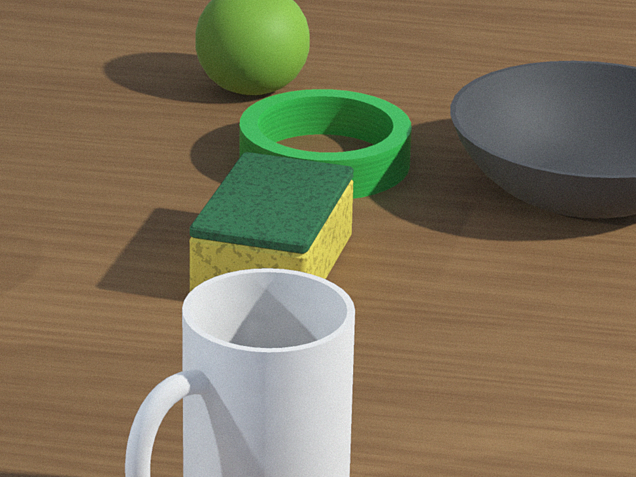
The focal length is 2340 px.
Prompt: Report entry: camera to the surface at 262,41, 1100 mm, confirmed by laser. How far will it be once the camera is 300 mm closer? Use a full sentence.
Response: Going by the figure you gave, it's 800 mm.

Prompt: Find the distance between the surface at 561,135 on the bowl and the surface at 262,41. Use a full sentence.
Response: Measured point to point, the surface at 561,135 on the bowl and the surface at 262,41 are 147 mm apart.

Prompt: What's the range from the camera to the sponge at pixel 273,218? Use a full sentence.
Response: In camera coordinates, the sponge at pixel 273,218 has a depth of 941 mm.

